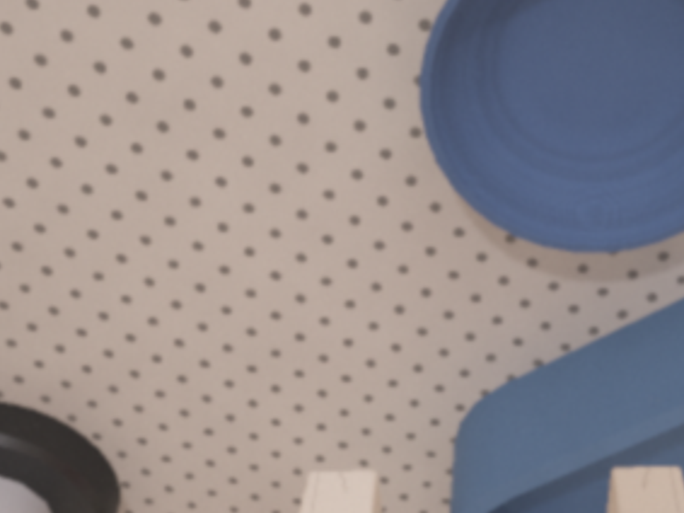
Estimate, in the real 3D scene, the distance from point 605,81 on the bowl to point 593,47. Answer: 0.5 inches
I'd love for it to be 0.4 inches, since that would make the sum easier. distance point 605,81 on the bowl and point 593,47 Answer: 0.5 inches
